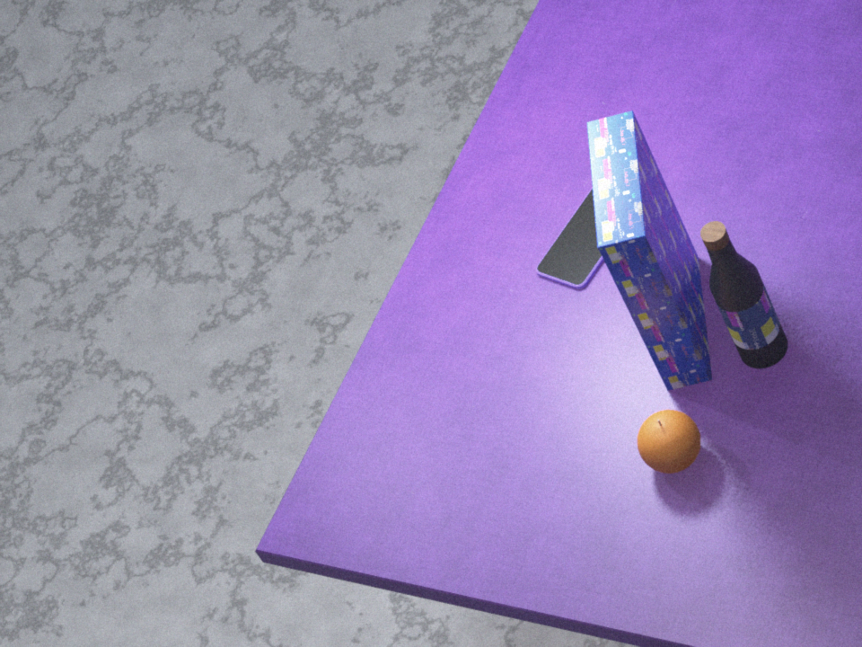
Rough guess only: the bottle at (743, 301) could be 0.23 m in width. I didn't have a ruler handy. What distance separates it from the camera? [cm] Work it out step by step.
Physical size ≈ 5.9 cm
Edges: (716, 304), (763, 284)
Apparent size = sqrt((763 - 716)^2 + (304 - 284)^2) = 51 px
Focal length ≈ 3020 px
Depth = focal length * physical size / apparent size = 3020 * 5.9 / 51 = 349.4 cm
